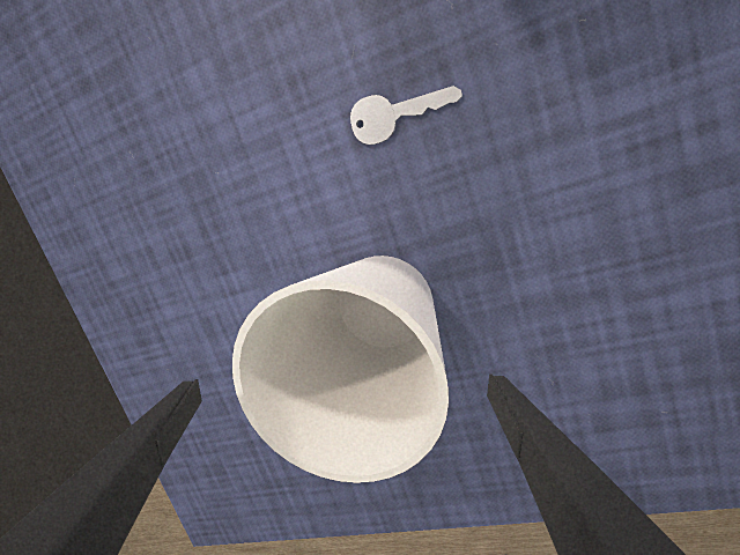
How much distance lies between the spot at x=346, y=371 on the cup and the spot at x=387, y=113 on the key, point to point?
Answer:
About 131 mm apart.
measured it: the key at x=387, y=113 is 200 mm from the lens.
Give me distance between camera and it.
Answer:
200 mm, going by the figure you gave.
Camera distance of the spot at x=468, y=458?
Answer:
247 mm.
